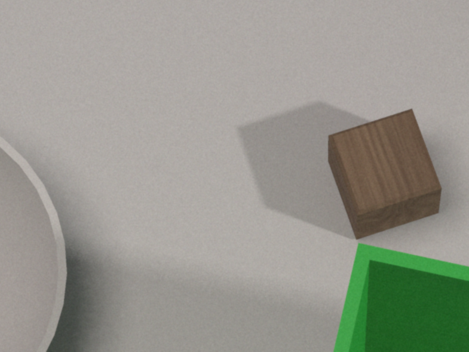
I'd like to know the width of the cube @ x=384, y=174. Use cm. 3.6
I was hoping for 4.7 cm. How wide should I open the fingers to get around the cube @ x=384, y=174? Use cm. 3.6
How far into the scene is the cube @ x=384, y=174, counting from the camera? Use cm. 96.9
